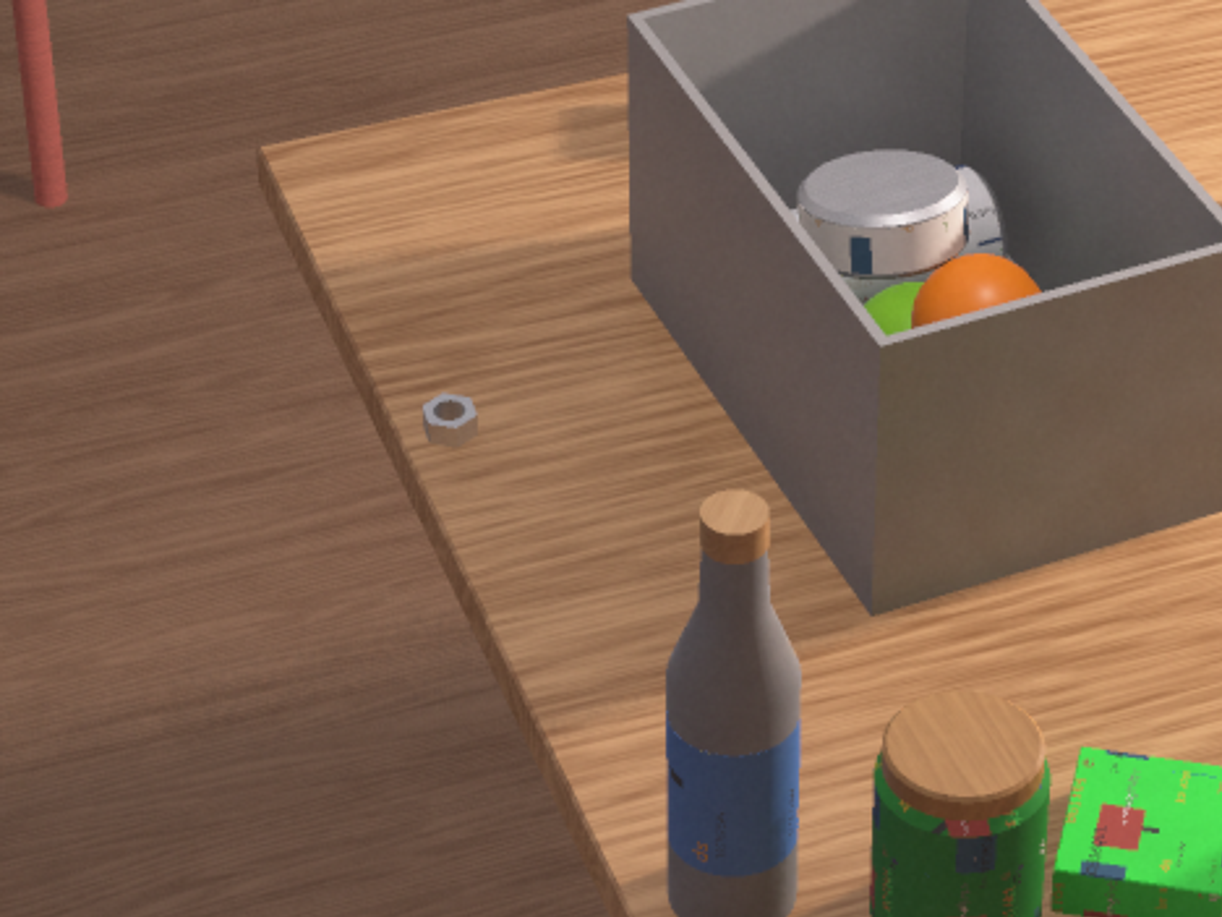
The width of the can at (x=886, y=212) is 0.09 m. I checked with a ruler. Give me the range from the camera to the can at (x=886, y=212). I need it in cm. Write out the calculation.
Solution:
Real size = 9.0 cm (from the question)
Endpoints: (800, 214), (967, 214)
Size in the image = 967 - 800 = 167 px
Focal length ≈ 4680 px
Distance = focal length · real size / size in the image = 4680 · 9.0 / 167 = 252.2 cm
